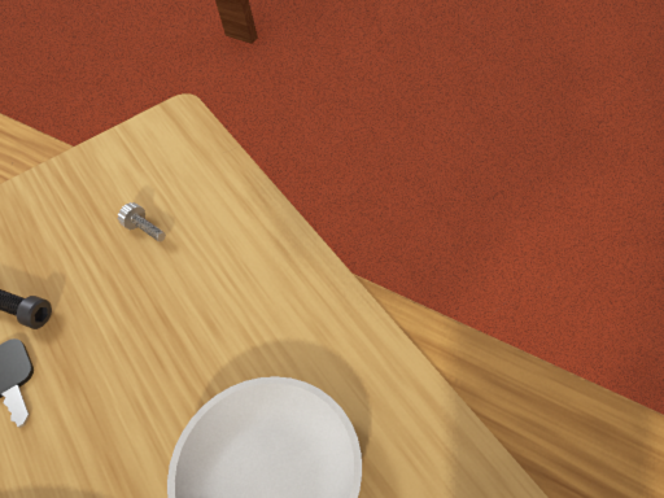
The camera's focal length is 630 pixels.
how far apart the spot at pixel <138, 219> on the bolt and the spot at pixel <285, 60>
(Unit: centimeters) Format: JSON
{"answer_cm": 154.7}

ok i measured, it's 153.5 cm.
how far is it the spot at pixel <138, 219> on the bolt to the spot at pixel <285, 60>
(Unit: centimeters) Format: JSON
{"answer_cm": 153.5}

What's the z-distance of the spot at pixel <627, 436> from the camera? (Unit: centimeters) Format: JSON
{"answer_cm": 25.2}

